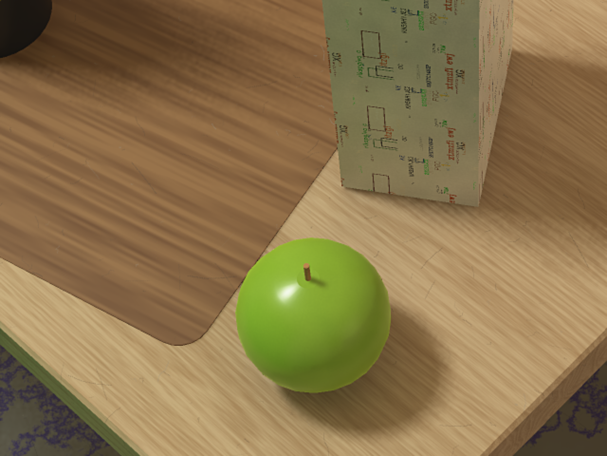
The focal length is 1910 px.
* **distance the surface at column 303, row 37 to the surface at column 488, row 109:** 12.2 centimetres
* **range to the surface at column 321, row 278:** 78.1 centimetres
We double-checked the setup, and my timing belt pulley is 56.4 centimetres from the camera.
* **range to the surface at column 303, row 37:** 92.3 centimetres
